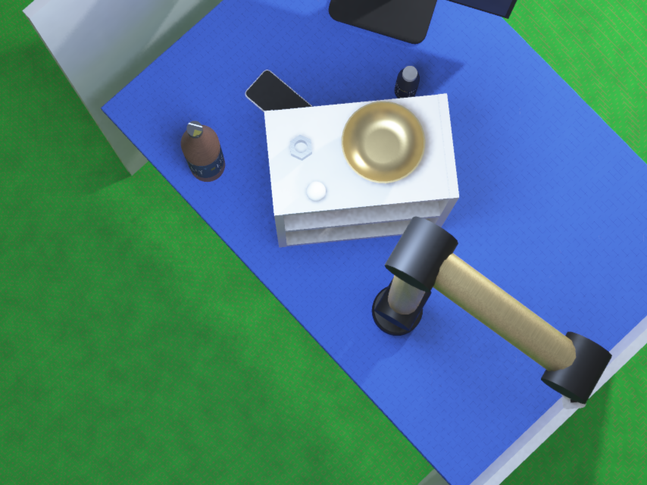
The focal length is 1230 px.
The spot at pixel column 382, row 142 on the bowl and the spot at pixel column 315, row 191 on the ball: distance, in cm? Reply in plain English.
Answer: Straight-line distance, the spot at pixel column 382, row 142 on the bowl to the spot at pixel column 315, row 191 on the ball: 16 centimeters.
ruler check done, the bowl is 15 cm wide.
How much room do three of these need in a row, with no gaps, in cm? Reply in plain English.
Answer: That comes to 45 centimeters.
